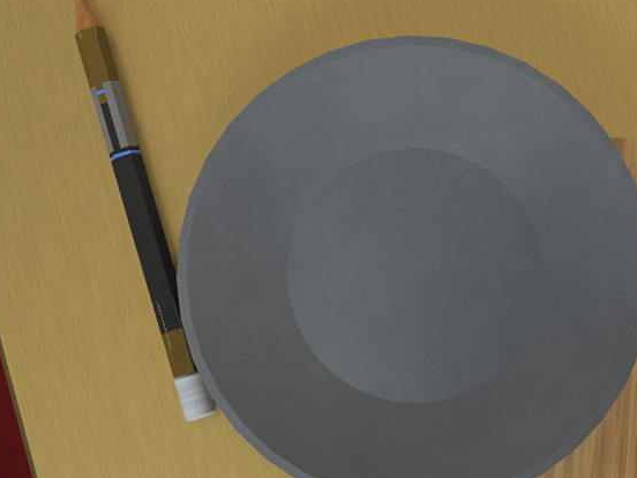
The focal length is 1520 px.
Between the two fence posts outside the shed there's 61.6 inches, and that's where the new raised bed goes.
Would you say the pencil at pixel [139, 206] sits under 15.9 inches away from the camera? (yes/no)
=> No
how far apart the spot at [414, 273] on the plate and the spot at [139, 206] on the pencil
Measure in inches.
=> 3.5 inches
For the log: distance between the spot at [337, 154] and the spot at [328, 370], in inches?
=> 2.7 inches
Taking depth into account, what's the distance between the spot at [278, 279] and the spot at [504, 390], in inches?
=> 3.1 inches
